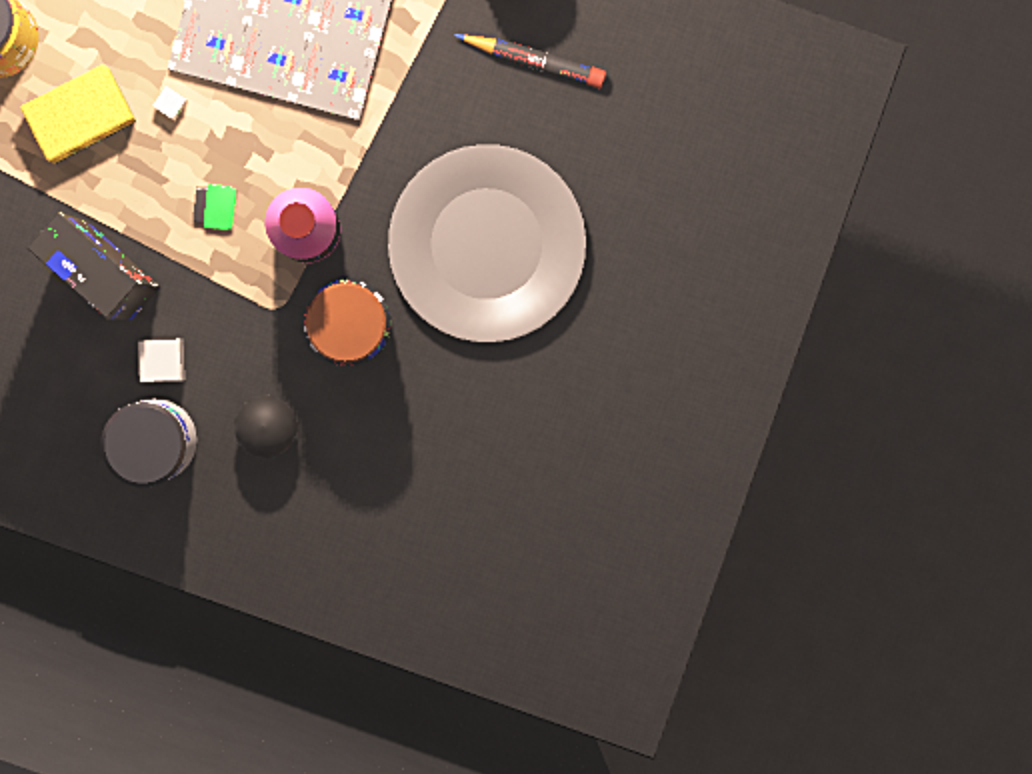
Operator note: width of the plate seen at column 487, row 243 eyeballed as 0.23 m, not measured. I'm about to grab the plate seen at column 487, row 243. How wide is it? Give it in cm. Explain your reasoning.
Depth ≈ 229.6 cm
Endpoints: (418, 174), (555, 311)
Size in the image = √((555 − 418)² + (311 − 174)²) = 194 px
Focal length ≈ 2540 px
True size = depth × size in the image ÷ focal length = 229.6 × 194 ÷ 2540 = 17.5 cm
